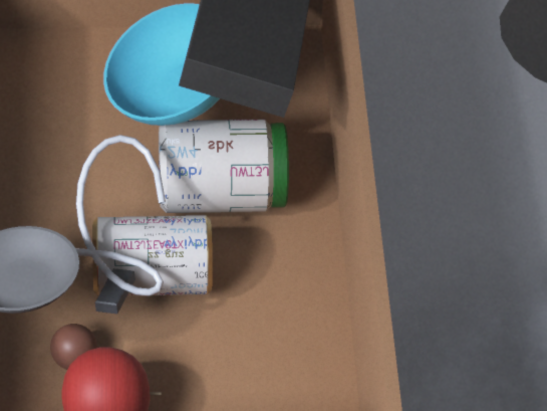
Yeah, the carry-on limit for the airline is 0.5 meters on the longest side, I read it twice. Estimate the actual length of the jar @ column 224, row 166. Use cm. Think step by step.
Depth ≈ 179.3 cm
Endpoints: (159, 166), (288, 166)
Apparent size = 288 - 159 = 129 px
Focal length ≈ 1900 px
Physical size = depth * apparent size / focal length = 179.3 * 129 / 1900 = 12.2 cm
